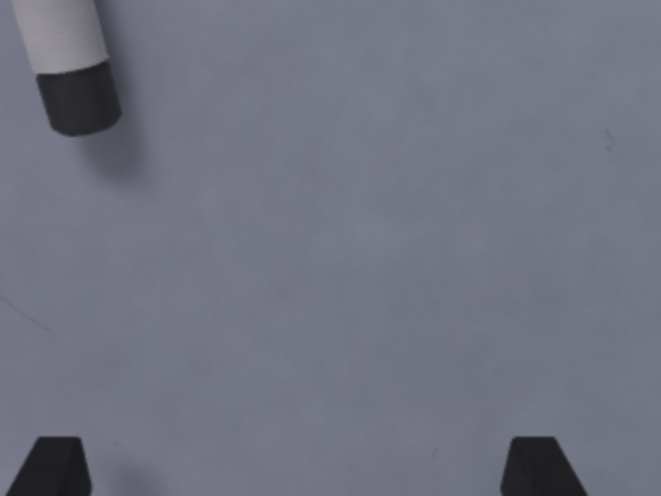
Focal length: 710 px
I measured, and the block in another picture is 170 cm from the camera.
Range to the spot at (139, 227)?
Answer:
about 11.5 cm
